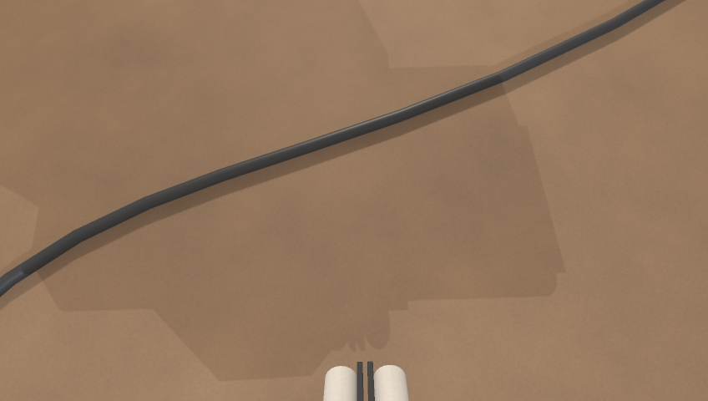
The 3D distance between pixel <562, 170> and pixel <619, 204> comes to 2.1 cm.
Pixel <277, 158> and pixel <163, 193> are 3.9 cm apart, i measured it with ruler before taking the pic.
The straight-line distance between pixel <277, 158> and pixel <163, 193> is 3.9 cm.
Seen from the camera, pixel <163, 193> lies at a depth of 17 cm.
